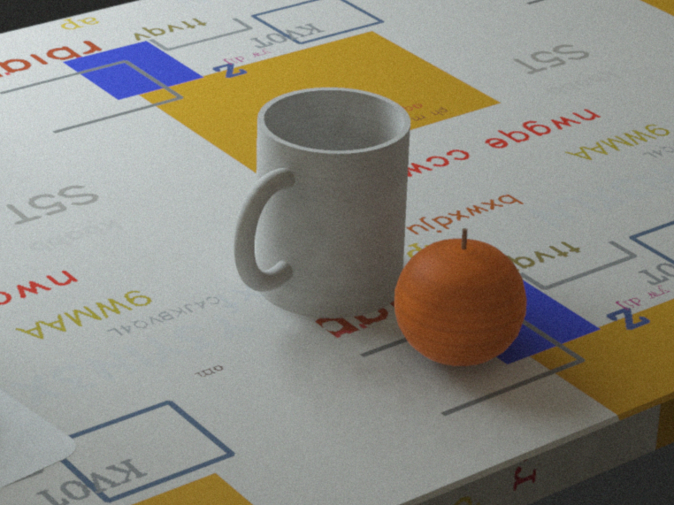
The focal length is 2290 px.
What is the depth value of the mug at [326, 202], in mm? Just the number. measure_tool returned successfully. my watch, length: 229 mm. 1086
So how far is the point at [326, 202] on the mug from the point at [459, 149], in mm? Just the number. 215
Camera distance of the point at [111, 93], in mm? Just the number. 1336
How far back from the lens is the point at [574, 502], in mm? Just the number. 2366
